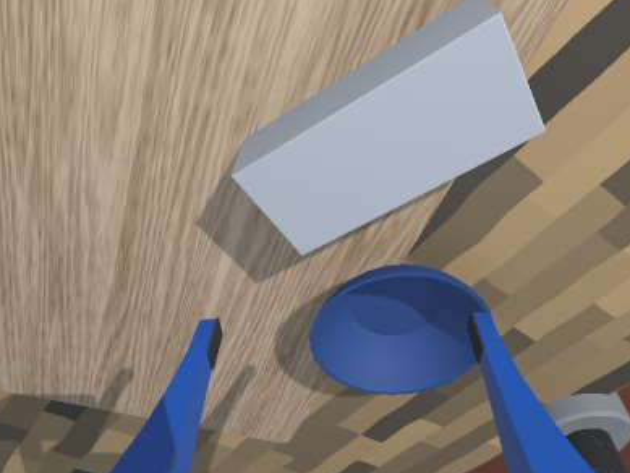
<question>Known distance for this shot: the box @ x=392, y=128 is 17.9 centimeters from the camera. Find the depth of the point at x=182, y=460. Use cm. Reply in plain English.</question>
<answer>It's 10.3 centimeters away.</answer>
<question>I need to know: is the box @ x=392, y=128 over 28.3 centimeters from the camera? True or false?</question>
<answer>false</answer>
